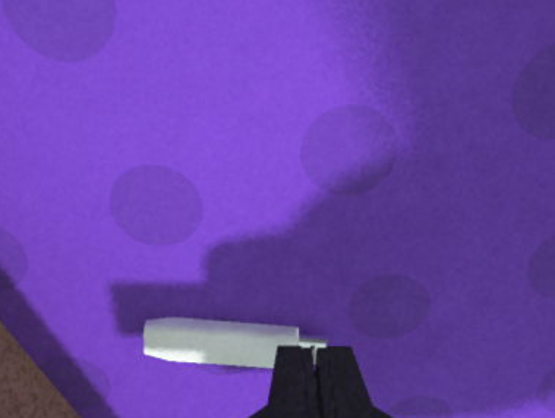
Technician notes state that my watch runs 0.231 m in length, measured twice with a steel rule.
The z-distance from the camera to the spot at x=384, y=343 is 0.127 m.
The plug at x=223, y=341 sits 0.119 m from the camera.
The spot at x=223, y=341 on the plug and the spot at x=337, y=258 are 0.033 m apart.
